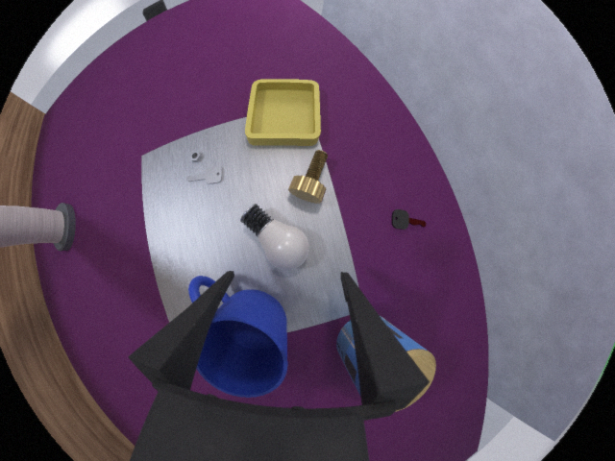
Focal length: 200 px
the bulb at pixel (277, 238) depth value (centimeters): 19
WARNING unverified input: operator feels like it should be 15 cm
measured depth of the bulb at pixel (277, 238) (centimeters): 19
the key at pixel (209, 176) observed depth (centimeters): 22
